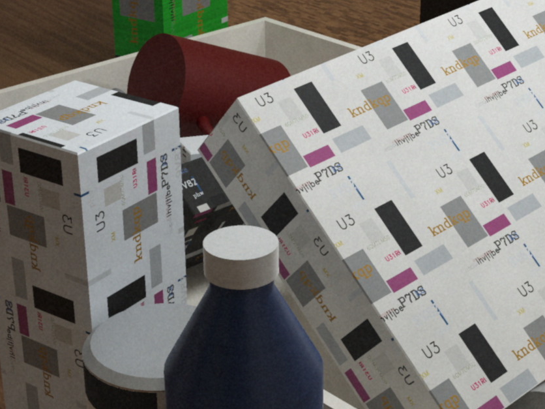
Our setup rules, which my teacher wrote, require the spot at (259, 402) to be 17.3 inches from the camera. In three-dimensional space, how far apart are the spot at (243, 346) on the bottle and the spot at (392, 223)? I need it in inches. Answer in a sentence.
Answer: That's roughly 7.5 inches.
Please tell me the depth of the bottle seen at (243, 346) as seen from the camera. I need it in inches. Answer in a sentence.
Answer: Its depth is about 19.2 inches.
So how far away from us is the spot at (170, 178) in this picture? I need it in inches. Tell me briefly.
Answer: Close to 24.3 inches.
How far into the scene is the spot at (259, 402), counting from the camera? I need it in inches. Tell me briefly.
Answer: Around 19.2 inches.
